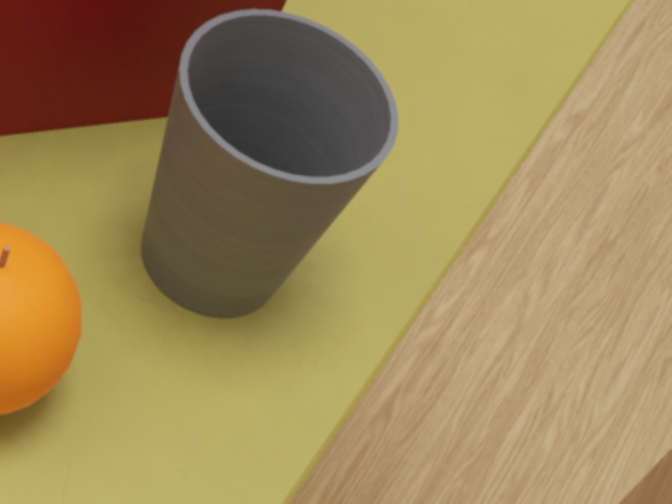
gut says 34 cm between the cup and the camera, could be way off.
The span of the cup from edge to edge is 8 cm.
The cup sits 68 cm from the camera.
